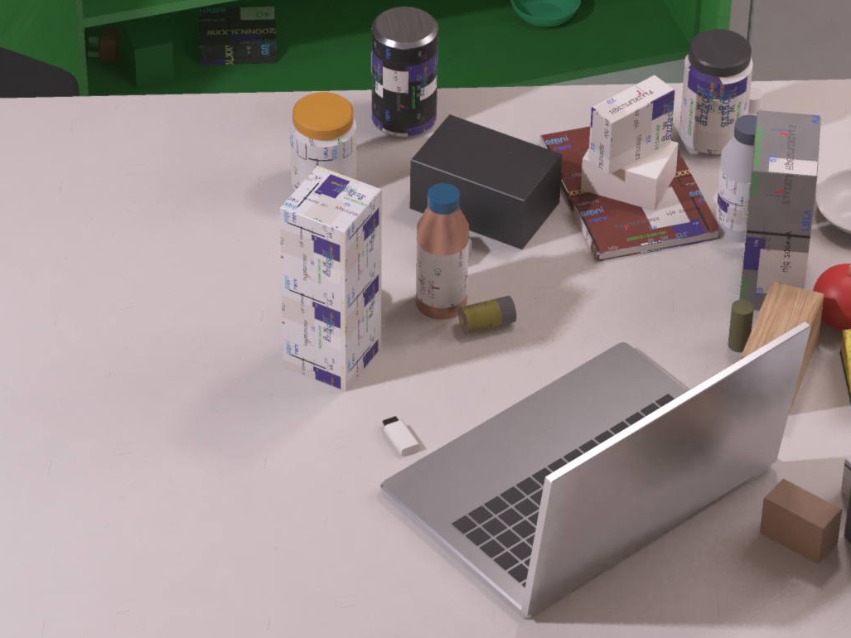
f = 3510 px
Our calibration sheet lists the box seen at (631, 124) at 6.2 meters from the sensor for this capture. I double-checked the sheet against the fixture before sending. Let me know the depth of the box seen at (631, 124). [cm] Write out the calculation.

Distance = 620.0 cm (your figure)
No estimate is needed, so the answer is 620.0 cm.
